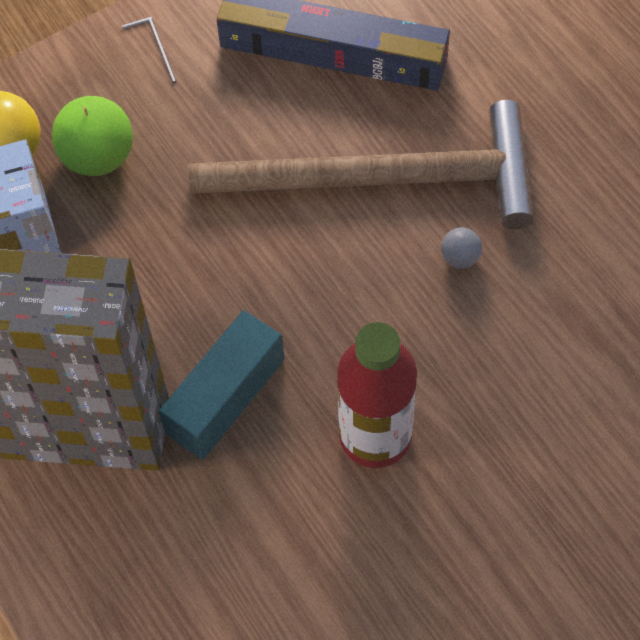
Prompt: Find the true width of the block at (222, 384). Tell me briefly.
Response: The block at (222, 384): about 50 millimeters.

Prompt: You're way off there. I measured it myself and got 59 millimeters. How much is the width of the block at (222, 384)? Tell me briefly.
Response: That's given as 59 millimeters.

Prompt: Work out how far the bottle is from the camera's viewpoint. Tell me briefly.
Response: The depth is 1200 millimeters.

